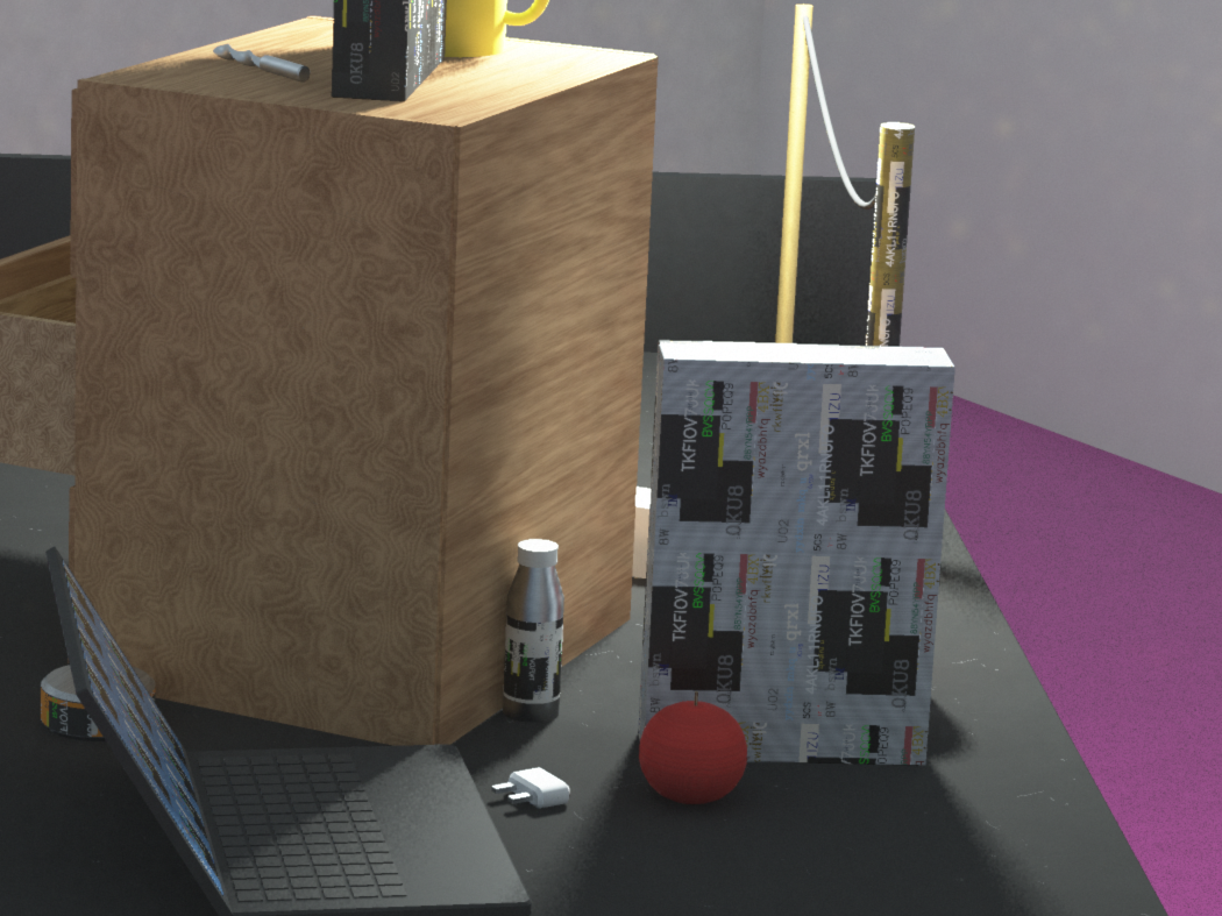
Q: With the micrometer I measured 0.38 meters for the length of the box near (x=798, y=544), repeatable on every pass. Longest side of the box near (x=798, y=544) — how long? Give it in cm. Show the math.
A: Real span = 38.0 cm (as stated)
No estimate is needed, so the answer is 38.0 cm.
